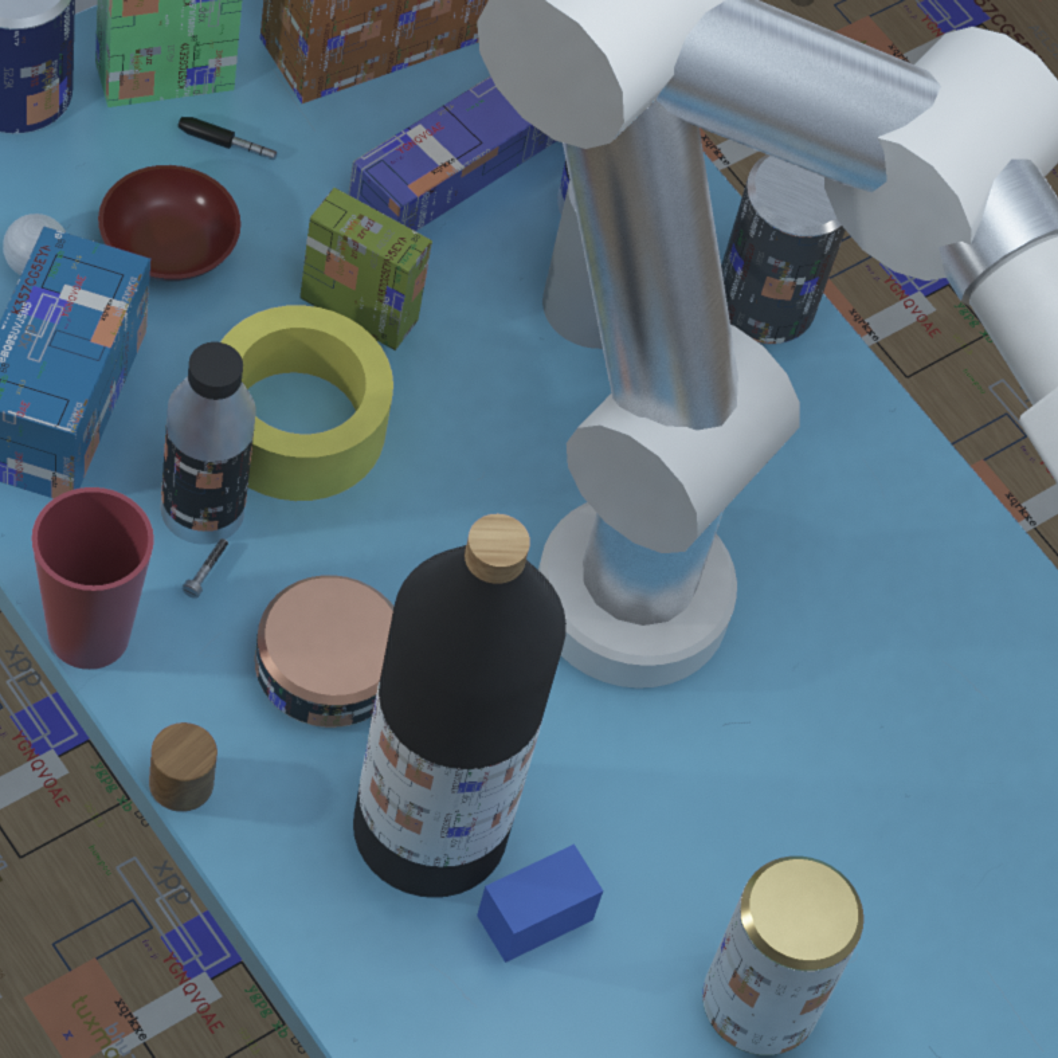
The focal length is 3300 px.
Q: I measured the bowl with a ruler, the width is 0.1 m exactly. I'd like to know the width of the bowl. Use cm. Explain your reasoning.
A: True size ≈ 10.0 cm, as given
There's nothing to calculate: the width is 10.0 cm.
